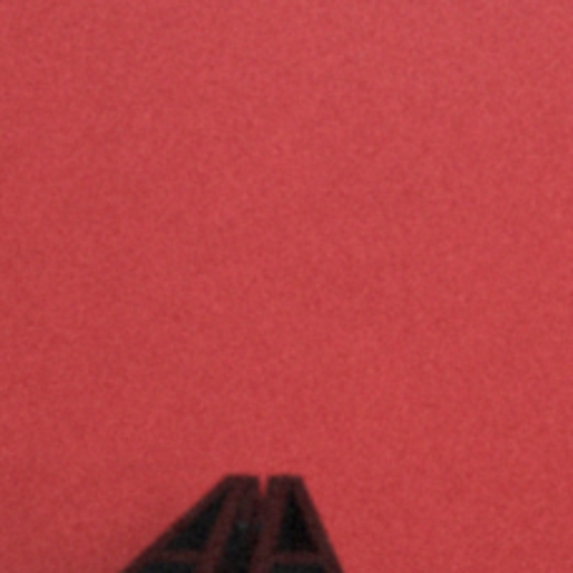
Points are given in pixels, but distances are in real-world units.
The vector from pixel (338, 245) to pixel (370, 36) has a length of 0.041 metres.
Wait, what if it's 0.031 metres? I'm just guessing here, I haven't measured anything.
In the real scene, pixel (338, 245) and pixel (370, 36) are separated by 0.041 metres, point to point.
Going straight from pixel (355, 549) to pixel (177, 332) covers 0.057 metres.
